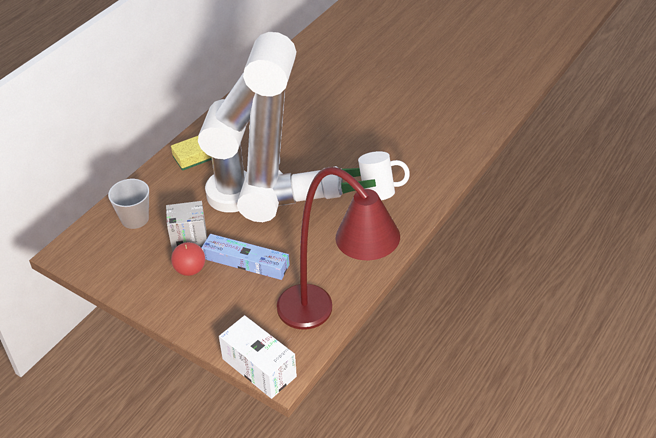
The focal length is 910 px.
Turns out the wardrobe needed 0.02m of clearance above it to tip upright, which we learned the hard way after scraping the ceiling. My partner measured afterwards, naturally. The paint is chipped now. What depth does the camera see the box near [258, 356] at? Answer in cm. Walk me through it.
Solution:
Physical size ≈ 9.3 cm
Edges: (242, 375), (272, 337)
Size in the image = sqrt((272 - 242)^2 + (375 - 337)^2) = 48 px
Depth = focal length * physical size / size in the image = 910 * 9.3 / 48 = 176.3 cm
